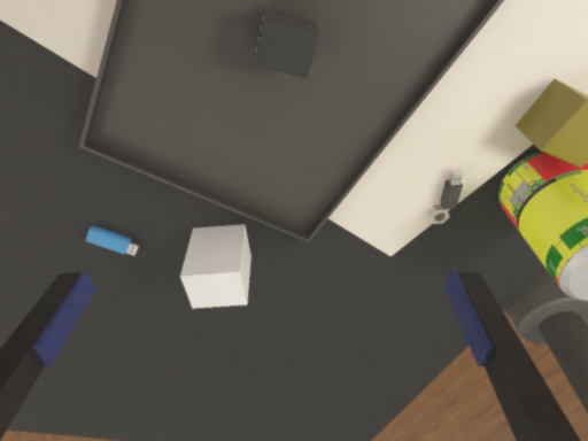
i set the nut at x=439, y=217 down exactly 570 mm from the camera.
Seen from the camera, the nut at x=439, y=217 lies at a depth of 570 mm.
